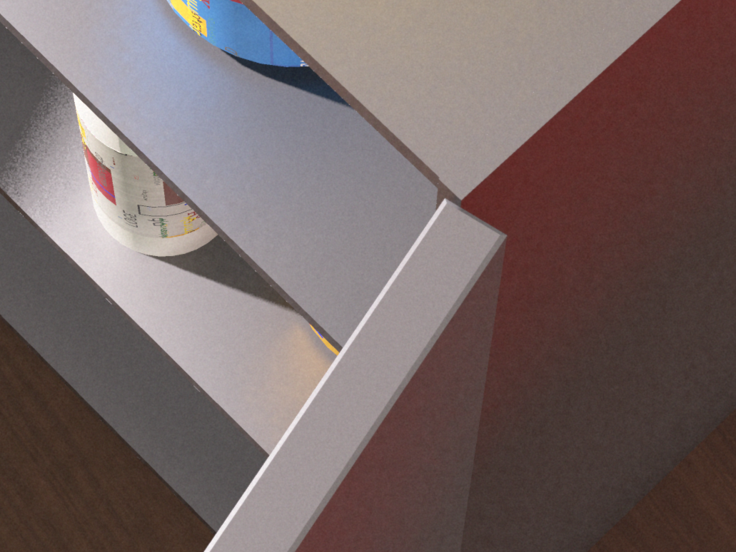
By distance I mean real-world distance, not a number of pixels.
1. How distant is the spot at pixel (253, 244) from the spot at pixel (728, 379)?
29.5 centimetres
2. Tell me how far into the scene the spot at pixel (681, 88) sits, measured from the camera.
69.4 centimetres
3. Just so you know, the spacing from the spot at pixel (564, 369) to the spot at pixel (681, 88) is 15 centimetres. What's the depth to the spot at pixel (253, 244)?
81 centimetres
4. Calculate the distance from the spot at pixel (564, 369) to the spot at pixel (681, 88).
15 centimetres
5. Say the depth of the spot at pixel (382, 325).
63.6 centimetres
